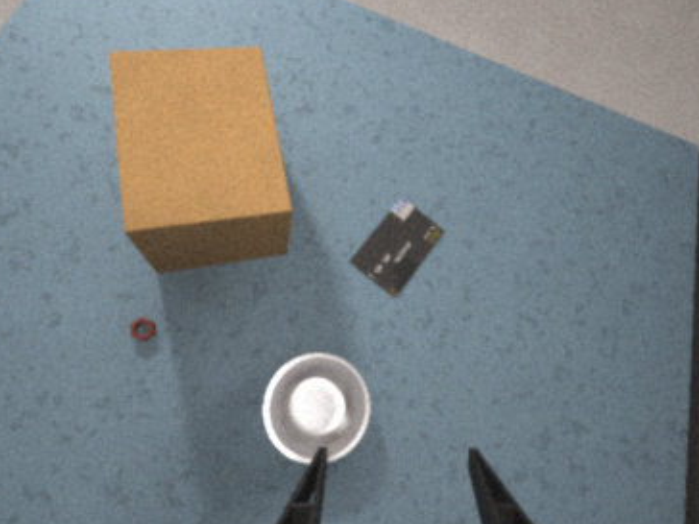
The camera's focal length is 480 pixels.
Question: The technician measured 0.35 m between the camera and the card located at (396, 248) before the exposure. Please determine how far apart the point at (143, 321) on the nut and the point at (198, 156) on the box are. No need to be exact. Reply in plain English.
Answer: 0.11 m

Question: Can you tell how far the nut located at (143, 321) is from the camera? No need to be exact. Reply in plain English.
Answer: 0.3 m.

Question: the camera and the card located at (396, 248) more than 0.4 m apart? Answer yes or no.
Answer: No.

